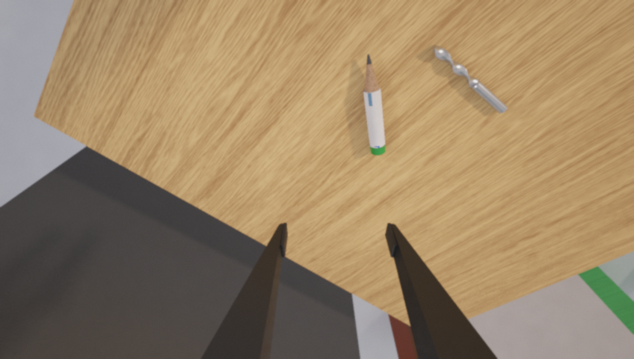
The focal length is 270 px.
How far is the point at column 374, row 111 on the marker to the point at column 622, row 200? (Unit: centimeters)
approximately 43 centimeters
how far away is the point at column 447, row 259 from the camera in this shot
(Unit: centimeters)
approximately 48.6 centimeters
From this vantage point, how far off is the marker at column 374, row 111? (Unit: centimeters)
approximately 29.9 centimeters
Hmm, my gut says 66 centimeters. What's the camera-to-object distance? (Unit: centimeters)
approximately 29.9 centimeters
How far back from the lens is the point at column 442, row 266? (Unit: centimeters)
approximately 49.8 centimeters
